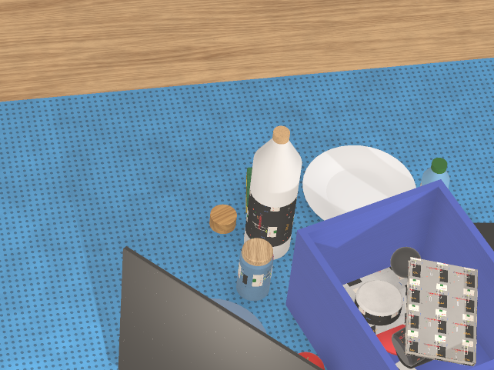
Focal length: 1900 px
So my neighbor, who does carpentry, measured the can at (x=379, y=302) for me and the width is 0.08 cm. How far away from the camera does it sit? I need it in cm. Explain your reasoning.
0.08 cm can't be right, so I'll go by the picture.
Actual size ≈ 8.2 cm
Endpoints: (355, 298), (401, 307)
Size in the image = √((401 − 355)² + (307 − 298)²) = 47 px
Distance from the camera = focal length × actual size / size in the image = 1900 × 8.2 / 47 = 331.5 cm
